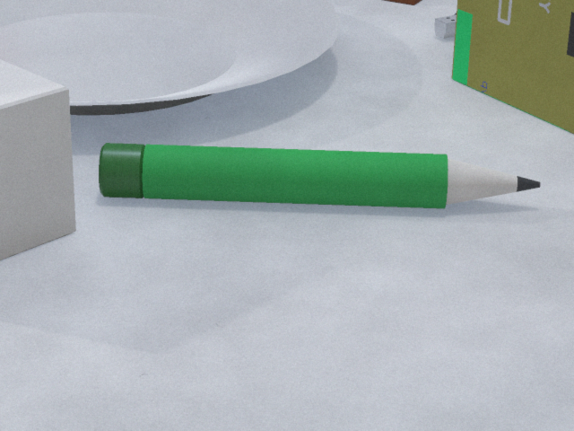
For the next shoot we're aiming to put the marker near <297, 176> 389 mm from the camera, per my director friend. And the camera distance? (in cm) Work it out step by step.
Real size ≈ 1.7 cm
Edge pixels: (318, 204), (320, 150)
Apparent size = √((320 - 318)² + (204 - 150)²) = 54 px
Focal length ≈ 1370 px
Distance from the camera = focal length · real size / apparent size = 1370 · 1.7 / 54 = 43.1 cm
